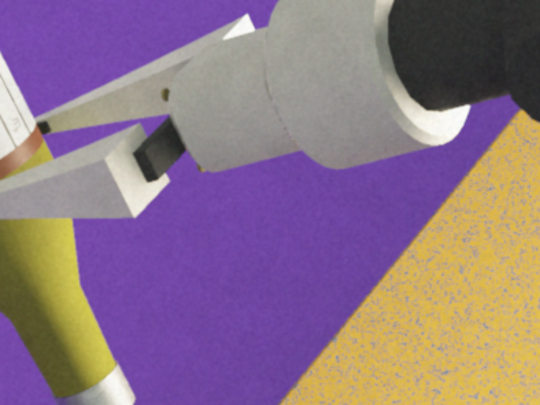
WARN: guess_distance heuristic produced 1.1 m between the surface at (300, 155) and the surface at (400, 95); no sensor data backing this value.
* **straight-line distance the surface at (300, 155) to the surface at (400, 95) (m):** 1.46
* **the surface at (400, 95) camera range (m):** 1.24
